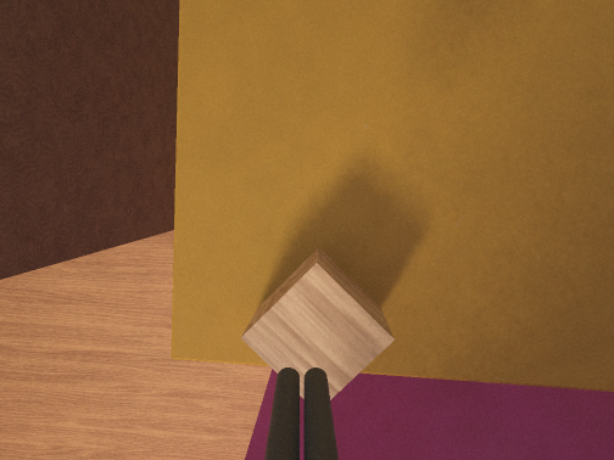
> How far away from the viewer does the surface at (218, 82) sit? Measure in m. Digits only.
0.222
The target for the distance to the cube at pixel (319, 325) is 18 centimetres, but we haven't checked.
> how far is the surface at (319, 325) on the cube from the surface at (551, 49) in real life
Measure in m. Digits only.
0.176
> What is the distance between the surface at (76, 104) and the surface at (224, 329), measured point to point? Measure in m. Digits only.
0.443
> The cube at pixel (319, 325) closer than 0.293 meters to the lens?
yes
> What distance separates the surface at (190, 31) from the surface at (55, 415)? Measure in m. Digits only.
1.094
